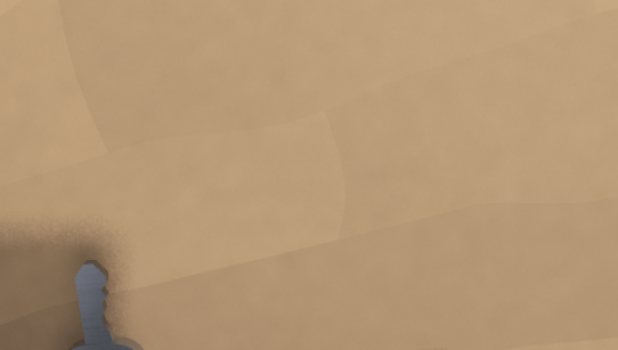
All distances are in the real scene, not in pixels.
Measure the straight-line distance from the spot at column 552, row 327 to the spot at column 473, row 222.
33 millimeters
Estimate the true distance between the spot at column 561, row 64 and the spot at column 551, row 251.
41 millimeters
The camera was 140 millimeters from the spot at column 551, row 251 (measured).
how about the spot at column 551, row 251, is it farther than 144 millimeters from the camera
no
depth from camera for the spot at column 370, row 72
128 millimeters
